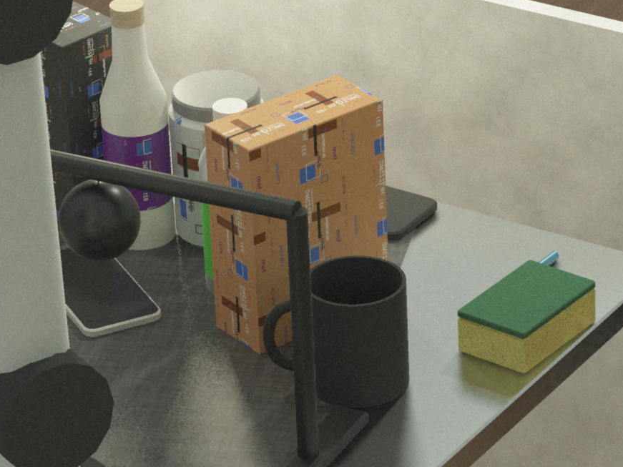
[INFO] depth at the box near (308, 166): 3.1 m
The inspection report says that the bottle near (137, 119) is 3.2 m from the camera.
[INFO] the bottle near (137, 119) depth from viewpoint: 3.2 m
